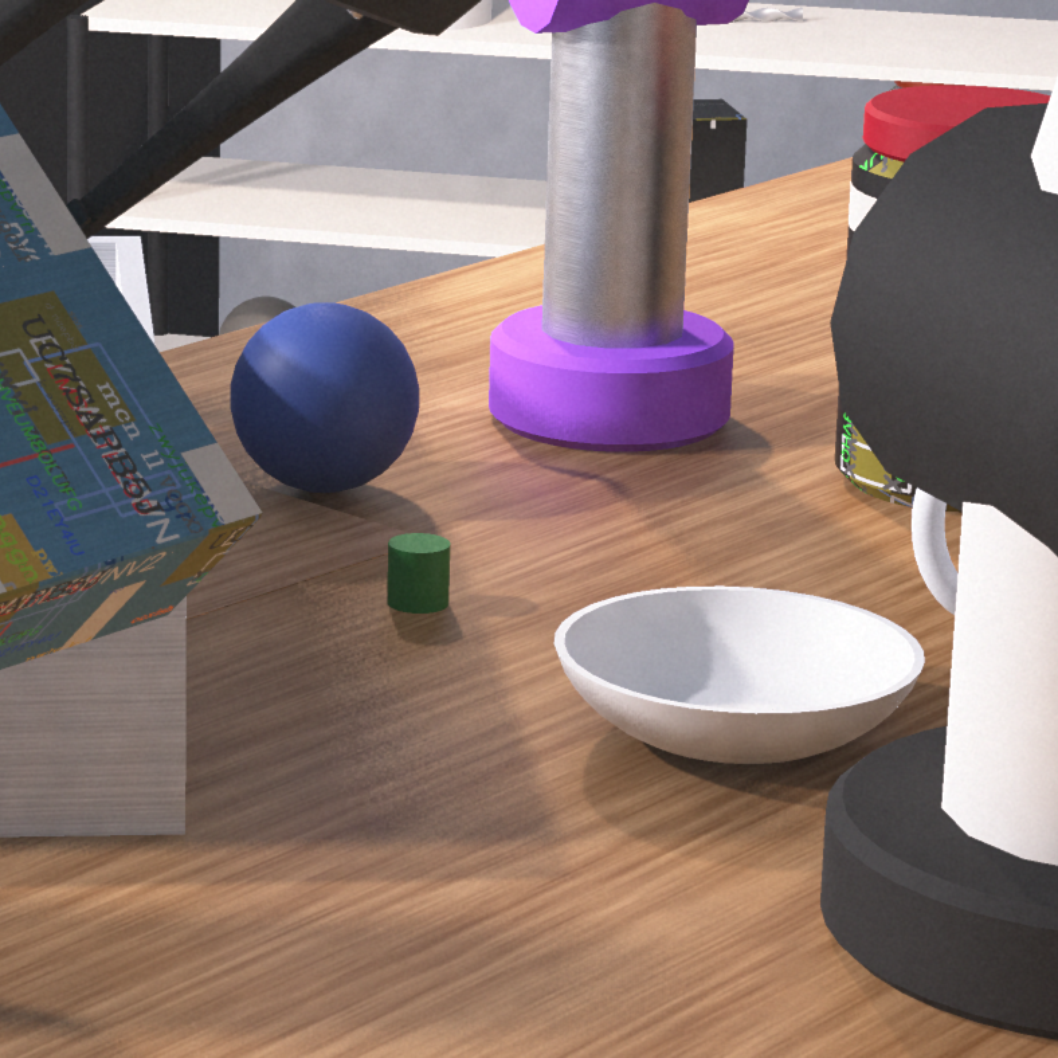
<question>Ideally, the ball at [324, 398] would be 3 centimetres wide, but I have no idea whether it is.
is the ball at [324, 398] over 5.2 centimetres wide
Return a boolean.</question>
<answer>true</answer>
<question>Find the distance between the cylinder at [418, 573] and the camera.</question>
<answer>~124.9 centimetres</answer>
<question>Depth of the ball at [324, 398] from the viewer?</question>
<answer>~133.2 centimetres</answer>
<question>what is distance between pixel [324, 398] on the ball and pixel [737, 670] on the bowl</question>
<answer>~21.1 centimetres</answer>
